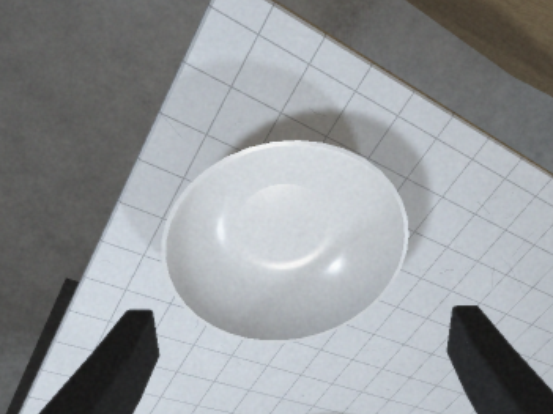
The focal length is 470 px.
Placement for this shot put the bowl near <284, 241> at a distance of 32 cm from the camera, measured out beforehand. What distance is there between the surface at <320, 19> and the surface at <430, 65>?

28.4 cm

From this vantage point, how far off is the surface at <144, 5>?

95.6 cm

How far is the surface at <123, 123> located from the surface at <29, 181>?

26.9 cm

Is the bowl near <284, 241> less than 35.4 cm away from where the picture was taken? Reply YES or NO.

YES

